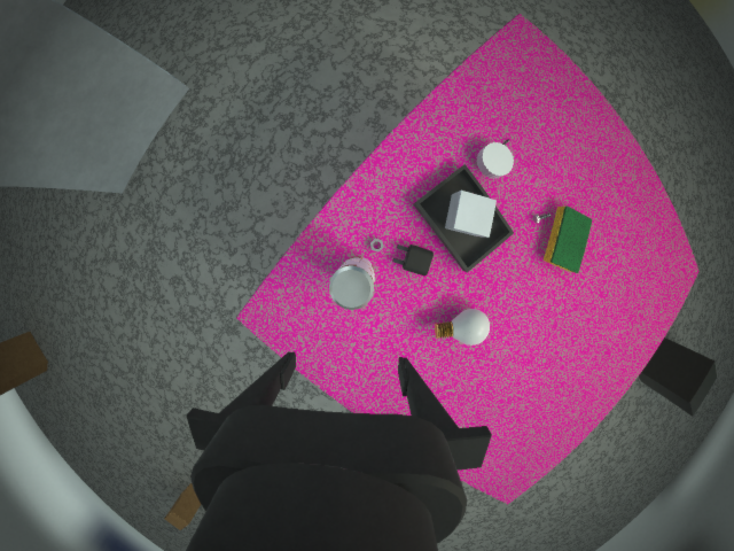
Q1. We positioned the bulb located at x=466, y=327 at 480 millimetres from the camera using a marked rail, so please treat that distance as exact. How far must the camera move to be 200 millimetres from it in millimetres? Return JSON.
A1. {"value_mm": 280}

